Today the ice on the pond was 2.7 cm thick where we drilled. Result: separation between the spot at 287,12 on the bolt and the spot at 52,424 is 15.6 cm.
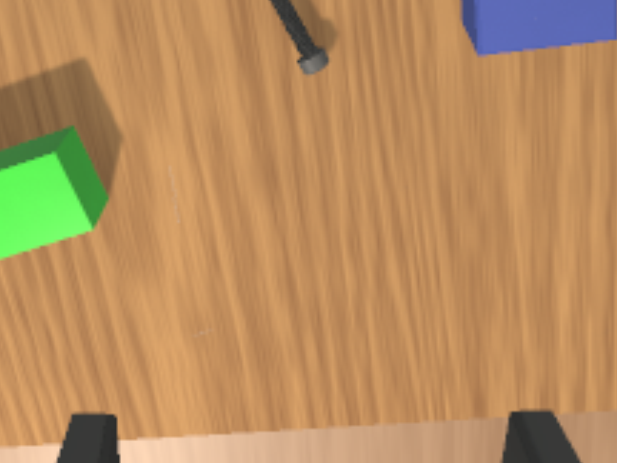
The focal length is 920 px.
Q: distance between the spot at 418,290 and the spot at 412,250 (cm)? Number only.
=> 1.3
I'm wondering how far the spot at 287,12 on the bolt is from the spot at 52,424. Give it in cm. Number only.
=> 15.6
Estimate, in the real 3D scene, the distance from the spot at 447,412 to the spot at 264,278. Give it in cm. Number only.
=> 7.1
